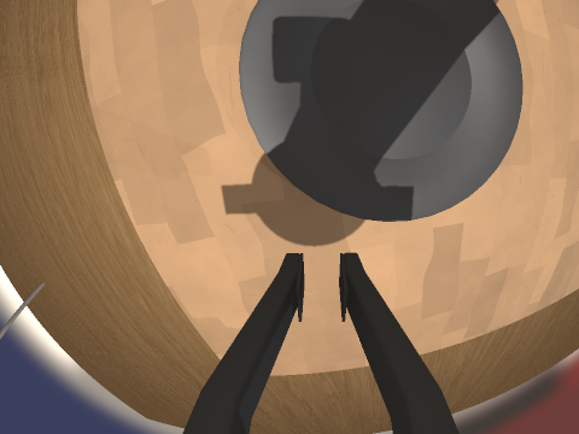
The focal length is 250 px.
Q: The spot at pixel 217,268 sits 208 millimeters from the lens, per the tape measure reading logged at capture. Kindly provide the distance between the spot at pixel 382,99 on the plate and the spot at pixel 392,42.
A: roughly 38 millimeters
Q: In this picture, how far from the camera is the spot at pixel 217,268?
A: 208 millimeters
